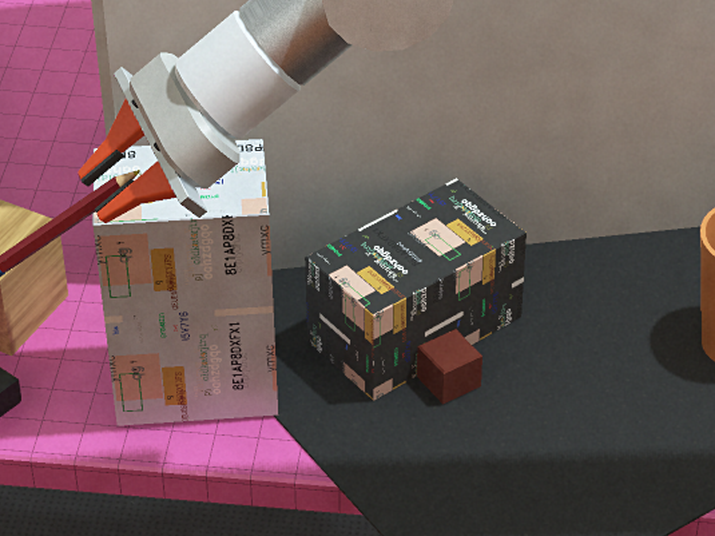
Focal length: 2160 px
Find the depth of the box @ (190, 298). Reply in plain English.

Maybe 1.27 meters.

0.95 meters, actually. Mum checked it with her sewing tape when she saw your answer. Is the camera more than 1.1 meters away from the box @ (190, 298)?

No

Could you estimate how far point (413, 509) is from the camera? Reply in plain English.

It's 0.96 meters away.

